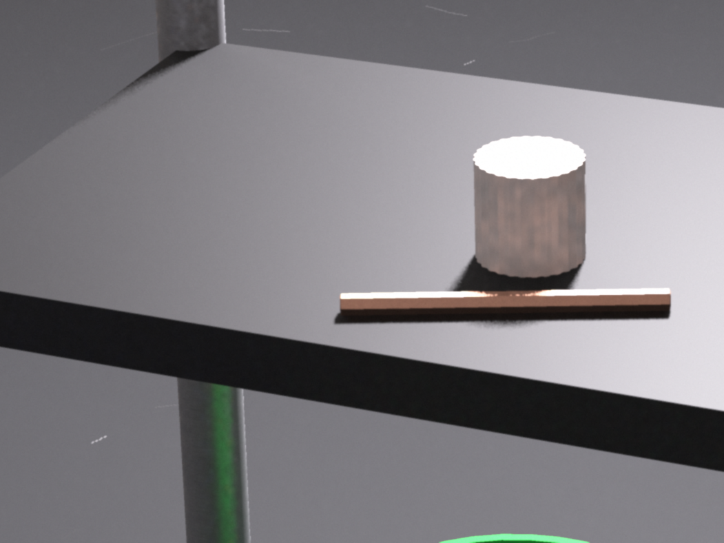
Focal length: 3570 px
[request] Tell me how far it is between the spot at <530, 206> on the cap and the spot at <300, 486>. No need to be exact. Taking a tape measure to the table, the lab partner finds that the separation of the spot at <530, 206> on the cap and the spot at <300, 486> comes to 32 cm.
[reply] 32 cm
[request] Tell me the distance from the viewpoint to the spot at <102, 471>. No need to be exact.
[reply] Depth: 97 cm.
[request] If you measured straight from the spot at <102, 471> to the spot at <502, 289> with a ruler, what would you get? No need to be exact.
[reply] Straight line: 34 cm.
